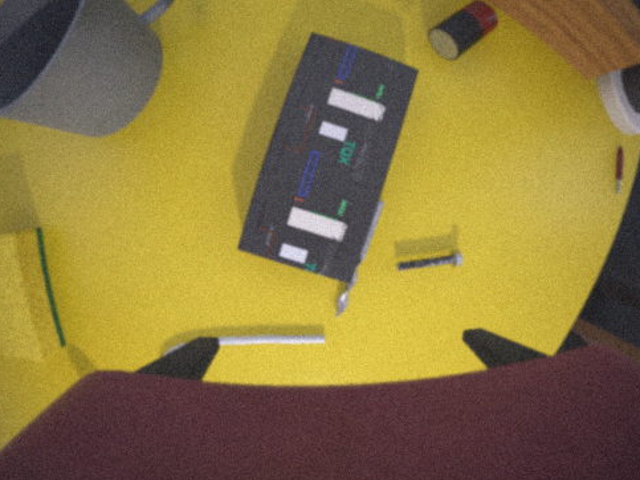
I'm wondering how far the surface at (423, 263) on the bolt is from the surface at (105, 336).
Approx. 23.8 centimeters
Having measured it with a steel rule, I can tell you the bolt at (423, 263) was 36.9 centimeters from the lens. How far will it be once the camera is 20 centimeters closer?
16.9 centimeters
